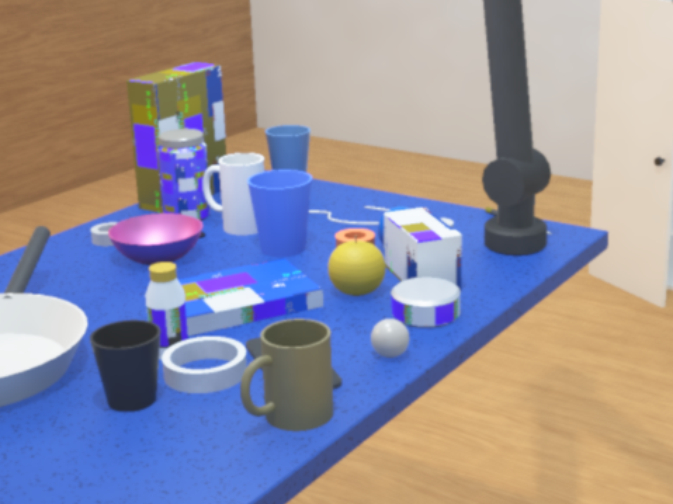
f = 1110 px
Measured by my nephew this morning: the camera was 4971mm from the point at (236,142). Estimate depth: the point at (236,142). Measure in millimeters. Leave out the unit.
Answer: 4971
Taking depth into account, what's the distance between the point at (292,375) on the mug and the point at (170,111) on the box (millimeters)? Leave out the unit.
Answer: 732
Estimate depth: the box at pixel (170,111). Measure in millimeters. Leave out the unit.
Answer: 1677
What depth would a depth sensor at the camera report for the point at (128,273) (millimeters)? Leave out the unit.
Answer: 1486
